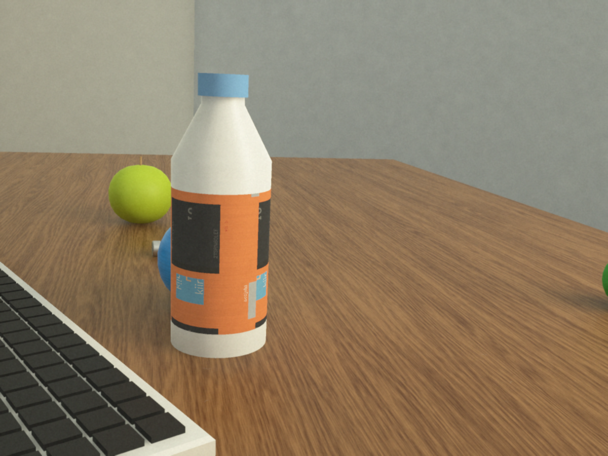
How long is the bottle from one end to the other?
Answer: It comes to about 0.168 m.
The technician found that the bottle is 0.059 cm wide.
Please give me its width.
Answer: That 0.059 cm doesn't fit this picture. I'd estimate 0.059 m.
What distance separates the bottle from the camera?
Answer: Roughly 0.385 m.
